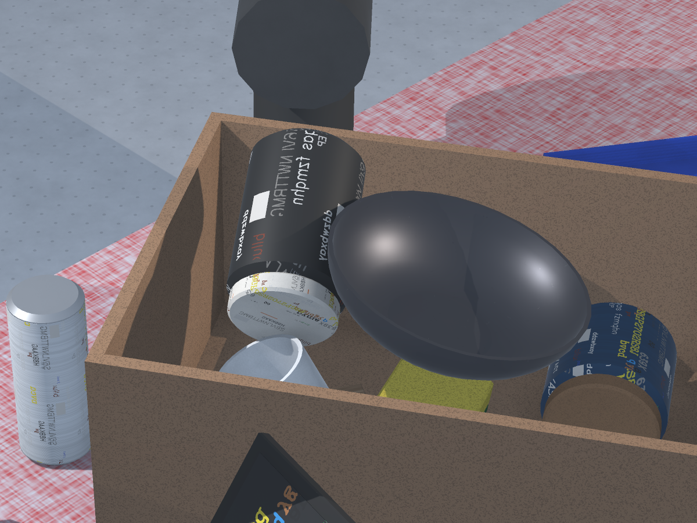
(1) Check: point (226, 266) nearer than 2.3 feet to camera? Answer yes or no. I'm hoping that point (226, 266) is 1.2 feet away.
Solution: no
